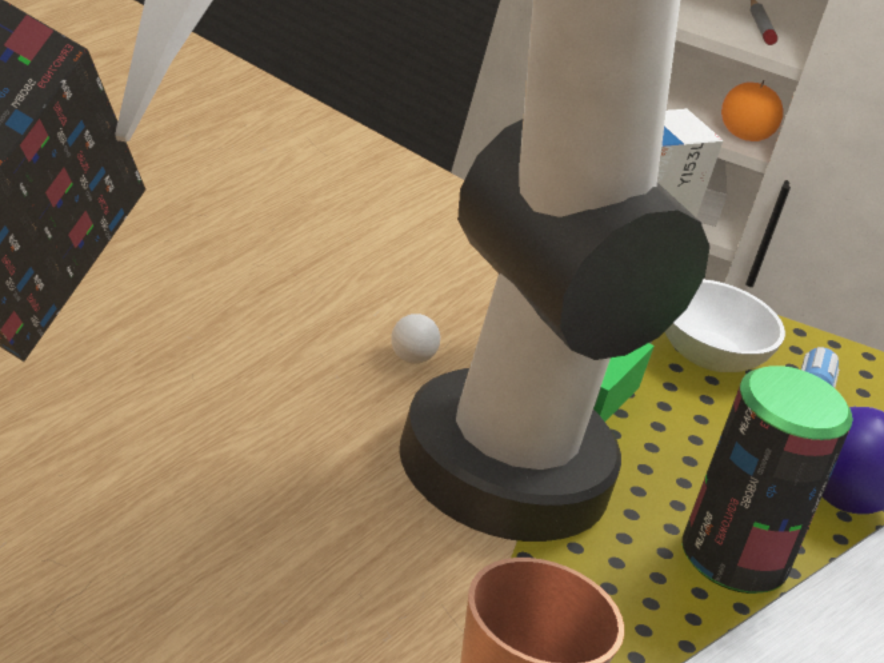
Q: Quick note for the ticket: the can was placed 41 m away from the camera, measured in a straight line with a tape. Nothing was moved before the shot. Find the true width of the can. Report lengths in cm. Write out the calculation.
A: 41 m can't be right, so I'll go by the picture.
Distance from the camera ≈ 125.4 cm
Endpoints: (712, 459), (819, 500)
Size in pixels = sqrt((819 - 712)^2 + (500 - 459)^2) = 115 px
Focal length ≈ 2200 px
Actual size = distance from the camera * size in pixels / focal length = 125.4 * 115 / 2200 = 6.6 cm
